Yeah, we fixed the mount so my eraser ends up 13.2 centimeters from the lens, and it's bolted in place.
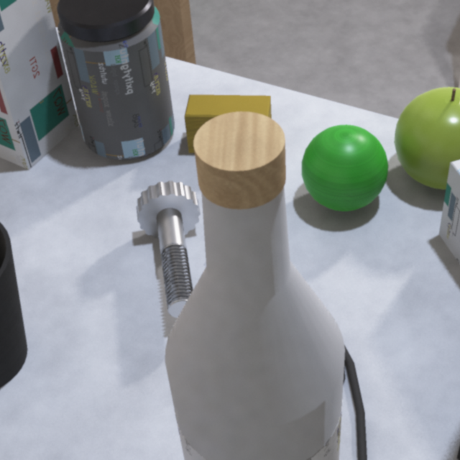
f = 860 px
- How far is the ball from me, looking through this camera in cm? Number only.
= 63.2
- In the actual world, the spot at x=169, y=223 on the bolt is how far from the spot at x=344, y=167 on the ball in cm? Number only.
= 13.5
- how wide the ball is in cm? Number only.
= 6.5
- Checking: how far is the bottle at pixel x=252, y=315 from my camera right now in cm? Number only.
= 31.8
